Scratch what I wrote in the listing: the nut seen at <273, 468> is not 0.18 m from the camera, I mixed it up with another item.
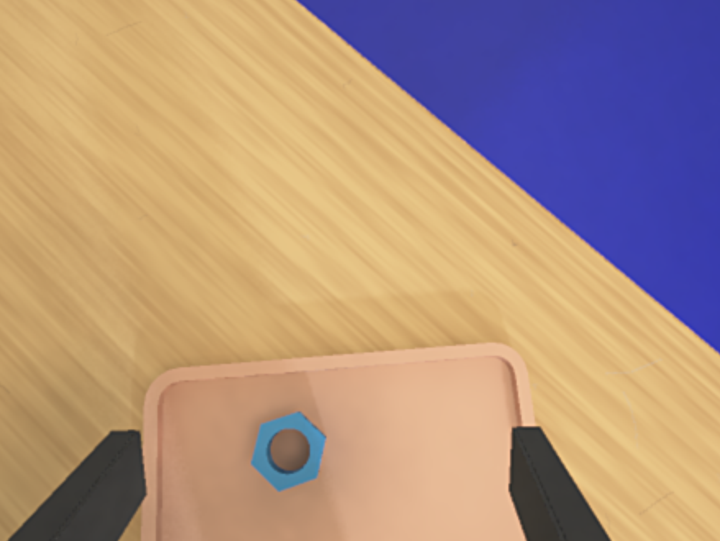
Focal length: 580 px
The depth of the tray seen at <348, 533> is 0.231 m.
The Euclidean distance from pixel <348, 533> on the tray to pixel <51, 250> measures 0.174 m.
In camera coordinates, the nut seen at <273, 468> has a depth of 0.224 m.
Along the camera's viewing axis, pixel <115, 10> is 0.284 m out.
